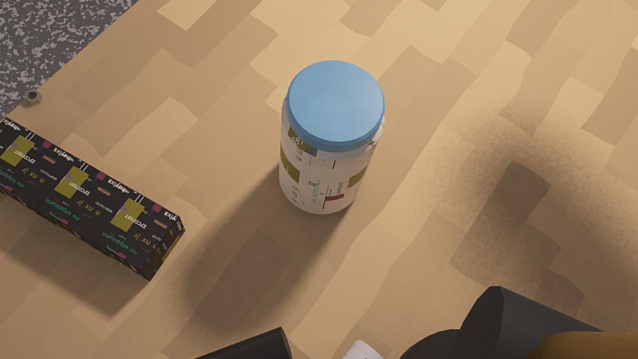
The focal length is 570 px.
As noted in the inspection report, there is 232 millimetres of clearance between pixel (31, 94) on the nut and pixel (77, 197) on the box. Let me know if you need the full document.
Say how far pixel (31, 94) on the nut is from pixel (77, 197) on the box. 232 millimetres
